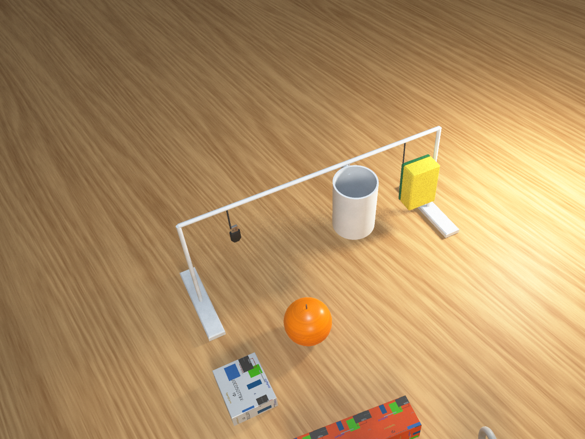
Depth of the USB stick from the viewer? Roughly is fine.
About 37in
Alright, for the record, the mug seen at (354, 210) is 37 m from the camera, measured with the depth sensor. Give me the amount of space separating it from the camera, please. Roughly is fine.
I think there's been a mix-up: it looks like 37in, not 37 m.
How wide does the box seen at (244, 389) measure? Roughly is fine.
About 3in
